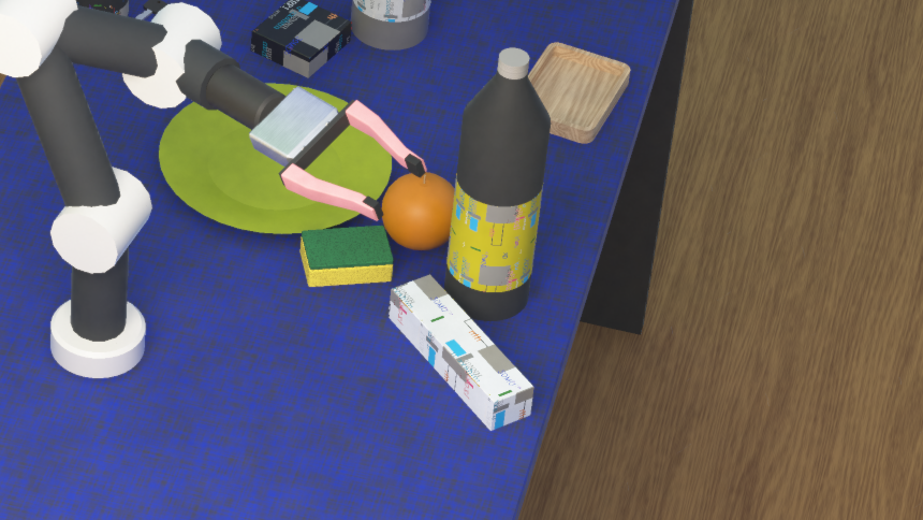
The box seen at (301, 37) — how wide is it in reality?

About 0.09 meters.

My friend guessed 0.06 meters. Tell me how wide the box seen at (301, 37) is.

About 0.09 meters.

